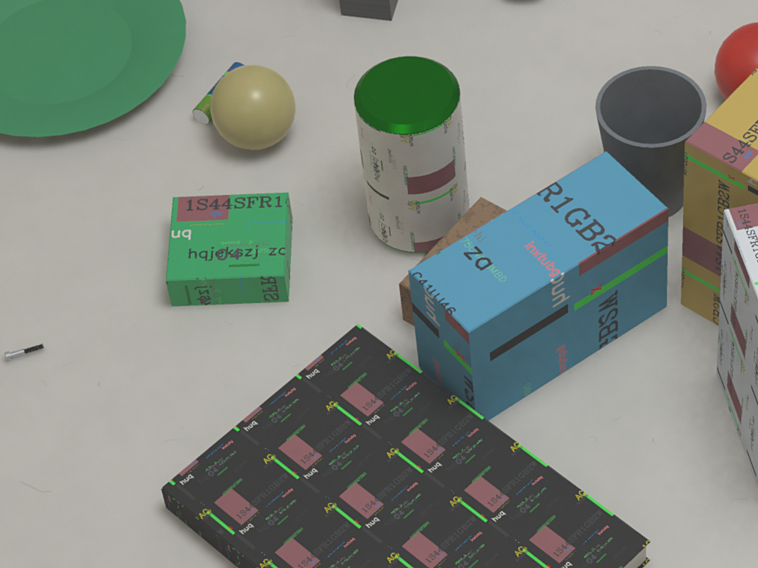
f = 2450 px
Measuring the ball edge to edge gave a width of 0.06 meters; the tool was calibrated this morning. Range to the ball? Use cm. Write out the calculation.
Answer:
Physical size = 6.0 cm (as stated)
Edges: (222, 77), (283, 137)
Size in pixels = sqrt((283 - 222)^2 + (137 - 77)^2) = 86 px
Depth = focal length * physical size / size in pixels = 2450 * 6.0 / 86 = 170.9 cm
